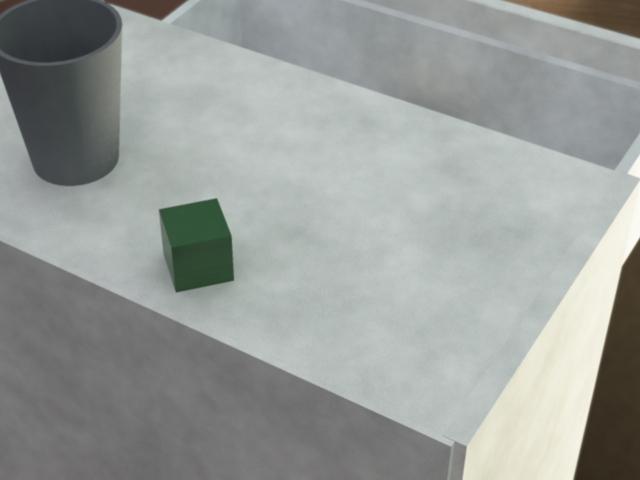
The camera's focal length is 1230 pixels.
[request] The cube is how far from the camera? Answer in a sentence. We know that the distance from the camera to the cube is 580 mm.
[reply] Relative to the camera, the cube sits at a depth of 580 mm.
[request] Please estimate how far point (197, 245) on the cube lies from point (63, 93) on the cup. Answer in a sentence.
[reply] The distance from point (197, 245) on the cube to point (63, 93) on the cup is 107 mm.
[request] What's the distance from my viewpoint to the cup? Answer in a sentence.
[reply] The depth at the cup is 612 mm.
